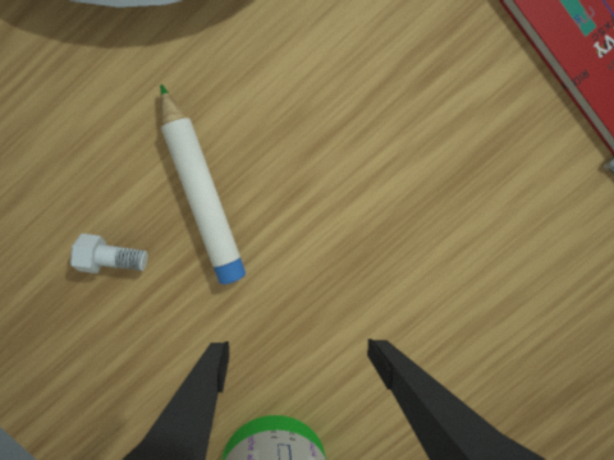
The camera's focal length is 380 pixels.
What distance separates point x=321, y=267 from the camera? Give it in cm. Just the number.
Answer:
23.3
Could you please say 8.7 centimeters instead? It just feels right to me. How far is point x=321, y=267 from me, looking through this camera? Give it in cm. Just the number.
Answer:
23.3
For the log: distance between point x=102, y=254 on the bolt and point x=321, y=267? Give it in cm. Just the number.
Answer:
12.5
